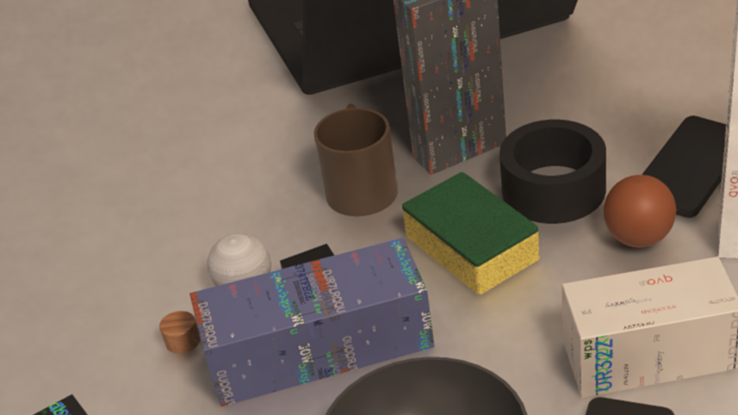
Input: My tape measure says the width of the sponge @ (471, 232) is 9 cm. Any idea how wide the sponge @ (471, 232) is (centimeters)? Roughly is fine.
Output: 9 cm wide.
